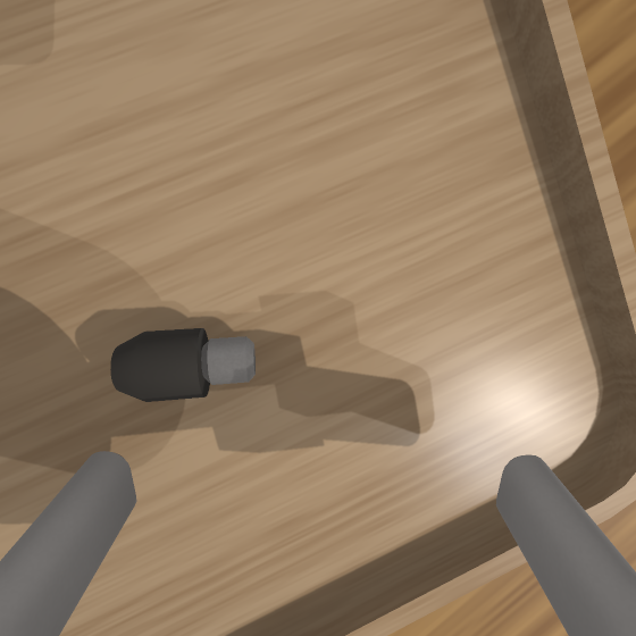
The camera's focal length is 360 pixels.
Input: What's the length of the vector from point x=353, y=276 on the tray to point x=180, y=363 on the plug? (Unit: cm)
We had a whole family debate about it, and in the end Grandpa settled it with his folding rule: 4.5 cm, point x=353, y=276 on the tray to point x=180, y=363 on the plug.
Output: I'll go with the given 4.5 centimetres.
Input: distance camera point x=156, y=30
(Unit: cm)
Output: The camera is 7.7 centimetres from point x=156, y=30.
